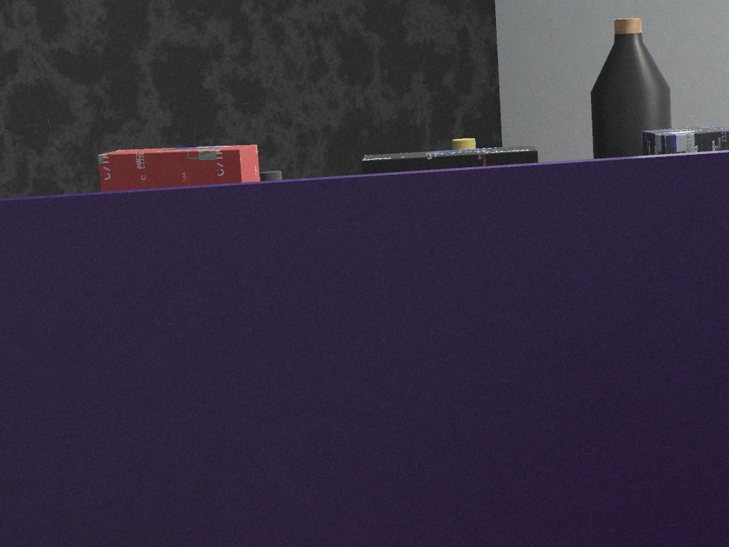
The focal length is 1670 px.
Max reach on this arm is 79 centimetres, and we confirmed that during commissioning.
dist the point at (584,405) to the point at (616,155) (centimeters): 44
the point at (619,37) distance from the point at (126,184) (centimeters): 56
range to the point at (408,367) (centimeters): 145
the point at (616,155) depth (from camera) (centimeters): 182
